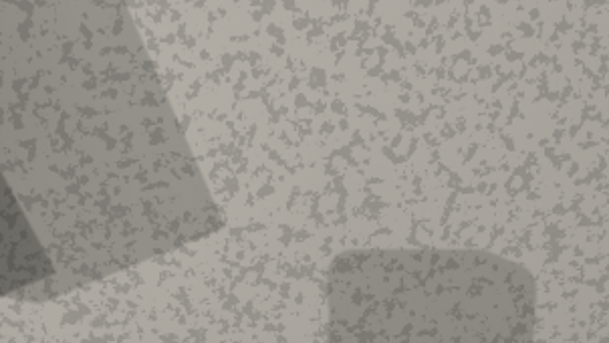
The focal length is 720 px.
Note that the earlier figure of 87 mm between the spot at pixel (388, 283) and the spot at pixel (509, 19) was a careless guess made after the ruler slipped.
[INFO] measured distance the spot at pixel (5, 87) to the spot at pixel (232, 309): 69 mm
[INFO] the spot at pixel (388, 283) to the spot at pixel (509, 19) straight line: 60 mm
